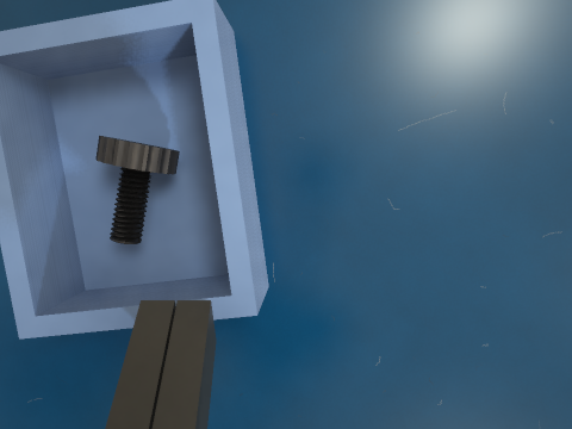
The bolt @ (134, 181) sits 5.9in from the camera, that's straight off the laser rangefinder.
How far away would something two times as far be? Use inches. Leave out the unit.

11.8

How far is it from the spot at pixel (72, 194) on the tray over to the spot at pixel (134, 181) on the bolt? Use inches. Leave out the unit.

1.6

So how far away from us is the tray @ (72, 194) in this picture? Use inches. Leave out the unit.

6.7

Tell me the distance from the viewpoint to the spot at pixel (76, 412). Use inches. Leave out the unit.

7.3

